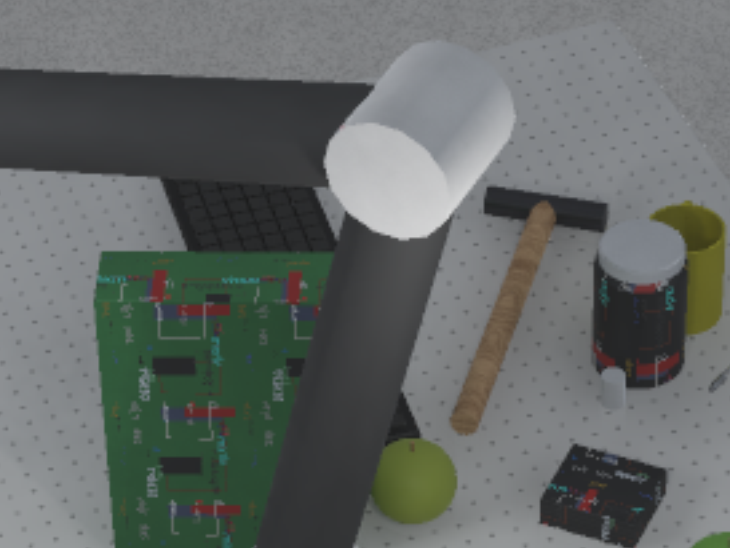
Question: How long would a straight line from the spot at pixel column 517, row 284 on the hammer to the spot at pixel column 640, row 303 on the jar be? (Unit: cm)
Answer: Roughly 17 cm.

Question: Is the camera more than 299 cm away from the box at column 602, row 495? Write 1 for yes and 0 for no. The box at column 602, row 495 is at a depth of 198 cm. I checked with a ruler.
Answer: 0.

